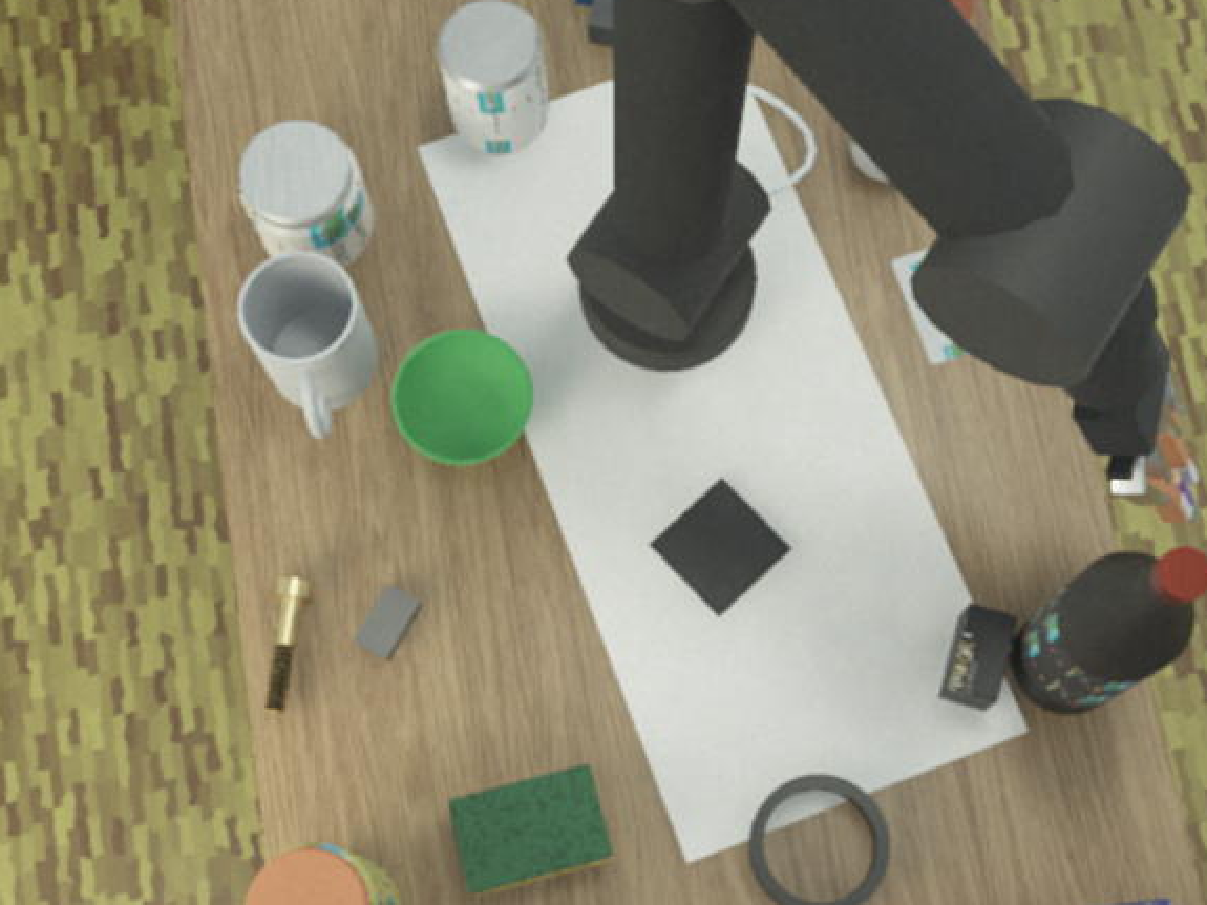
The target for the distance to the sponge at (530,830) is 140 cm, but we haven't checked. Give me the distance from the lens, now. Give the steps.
Actual size ≈ 9.9 cm
Edge pixels: (457, 849), (601, 811)
Apparent size = sqrt((601 - 457)^2 + (849 - 811)^2) = 149 px
Focal length ≈ 1860 px
Distance from the camera = focal length * actual size / apparent size = 1860 * 9.9 / 149 = 123.6 cm
